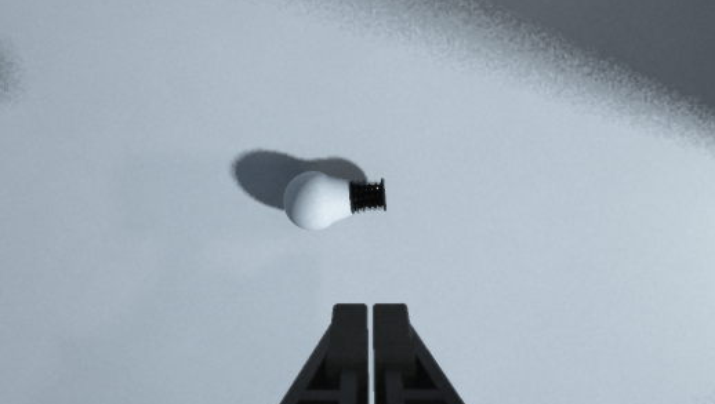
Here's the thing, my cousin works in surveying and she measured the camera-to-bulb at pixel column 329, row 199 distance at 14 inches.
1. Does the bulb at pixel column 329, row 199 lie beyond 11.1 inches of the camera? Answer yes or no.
yes
